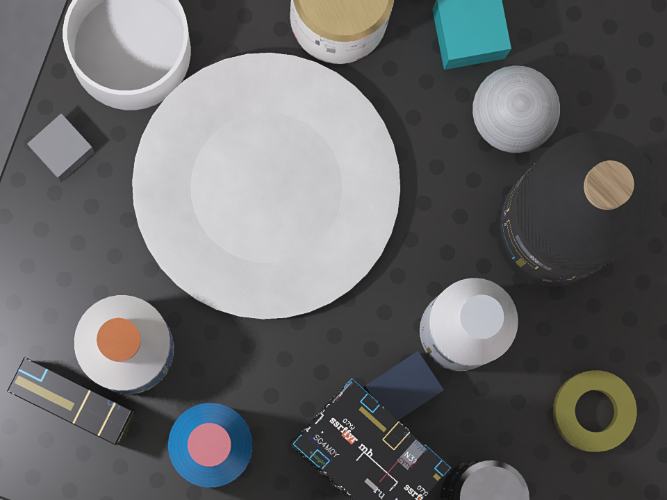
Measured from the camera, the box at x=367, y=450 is 5.7 feet away.
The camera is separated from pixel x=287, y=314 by 6.2 feet.
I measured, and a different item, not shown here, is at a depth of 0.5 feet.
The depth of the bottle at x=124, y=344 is 5.8 feet.
